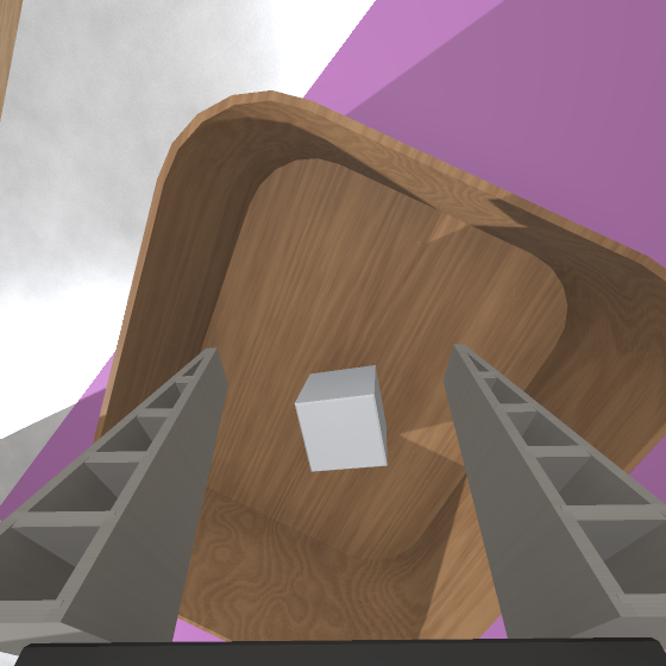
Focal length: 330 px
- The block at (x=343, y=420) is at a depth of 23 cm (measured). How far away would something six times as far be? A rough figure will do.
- That would be 138 cm.
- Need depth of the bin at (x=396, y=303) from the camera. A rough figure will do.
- The depth at the bin at (x=396, y=303) is 26 cm.
